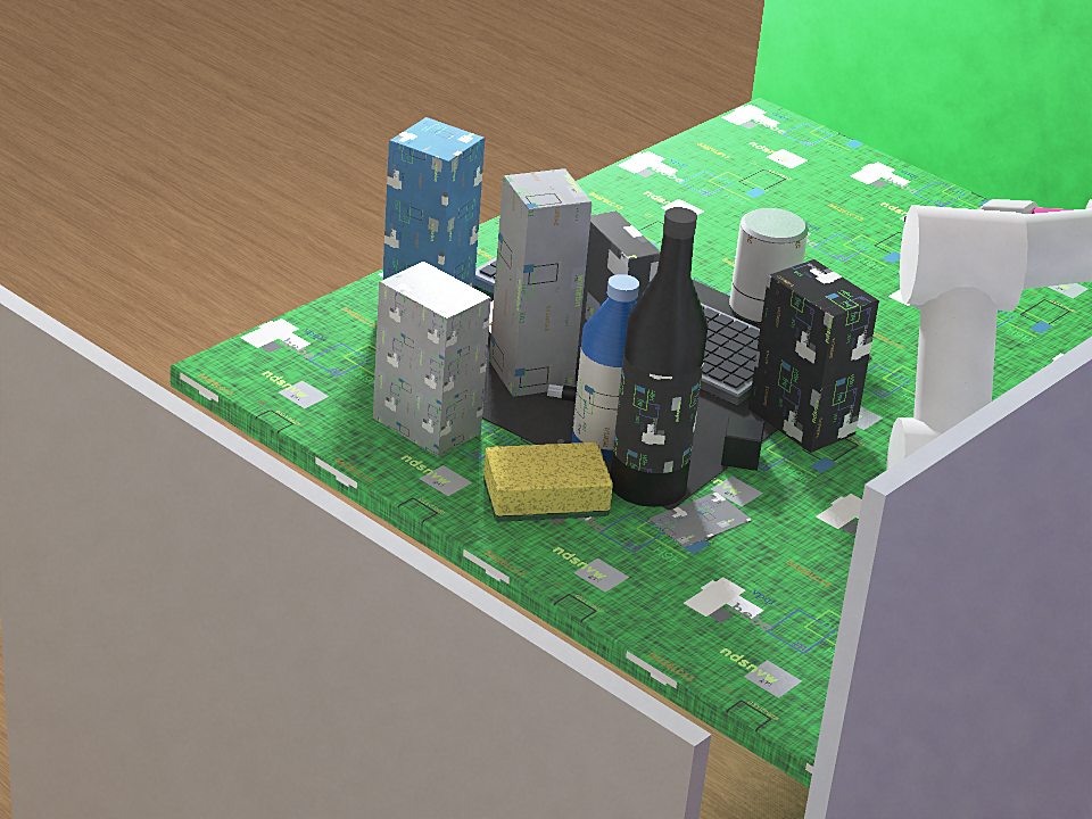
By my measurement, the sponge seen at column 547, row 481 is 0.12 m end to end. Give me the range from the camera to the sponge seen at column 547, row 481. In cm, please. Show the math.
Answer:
True span = 12.0 cm (as stated)
Edge pixels: (485, 484), (610, 478)
Span in the image = sqrt((610 - 485)^2 + (484 - 478)^2) = 125 px
Focal length: about 2420 px
Depth = focal length * true span / span in the image = 2420 * 12.0 / 125 = 232.3 cm
